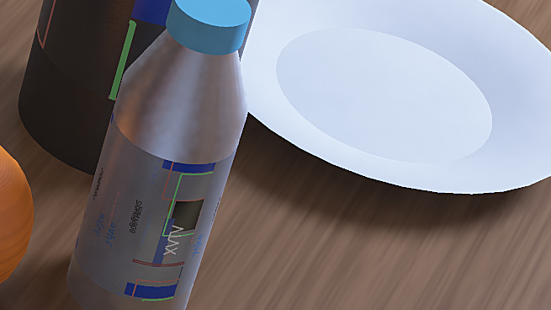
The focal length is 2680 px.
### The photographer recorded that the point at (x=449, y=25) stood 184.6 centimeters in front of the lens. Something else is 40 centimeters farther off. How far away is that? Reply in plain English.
It works out to 224.6 centimeters.

